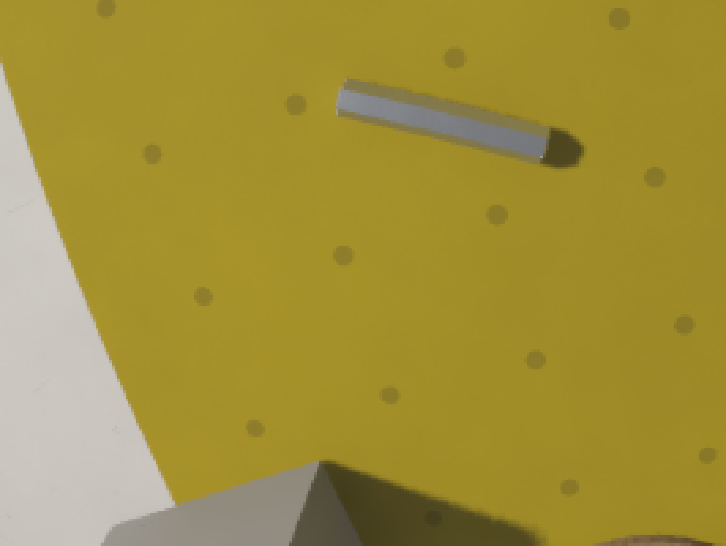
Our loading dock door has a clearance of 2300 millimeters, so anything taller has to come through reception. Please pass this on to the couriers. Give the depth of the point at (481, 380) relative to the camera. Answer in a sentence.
The camera is 220 millimeters from the point at (481, 380).

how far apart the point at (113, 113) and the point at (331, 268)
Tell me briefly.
Around 68 millimeters, point to point.

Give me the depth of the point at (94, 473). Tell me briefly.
Estimated at 247 millimeters.

